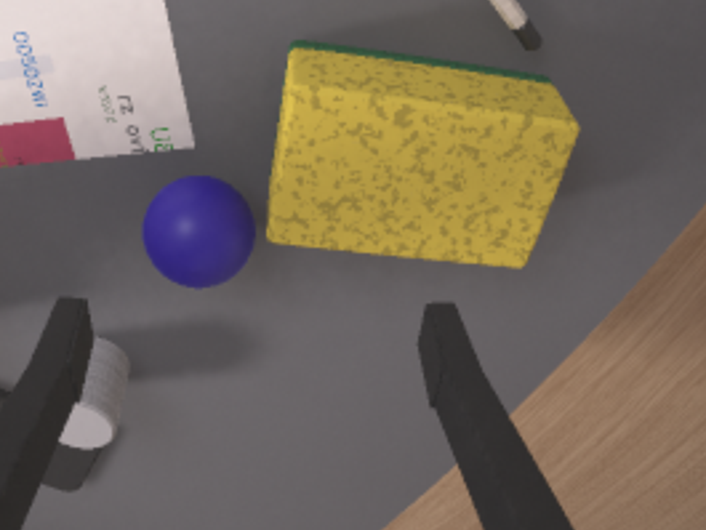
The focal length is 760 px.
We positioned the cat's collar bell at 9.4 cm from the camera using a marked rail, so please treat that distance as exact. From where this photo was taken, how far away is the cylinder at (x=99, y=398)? 32.2 cm
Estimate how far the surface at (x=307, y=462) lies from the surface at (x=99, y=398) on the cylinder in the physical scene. 14.1 cm
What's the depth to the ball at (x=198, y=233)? 26 cm
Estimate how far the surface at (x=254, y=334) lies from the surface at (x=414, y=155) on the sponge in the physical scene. 14 cm
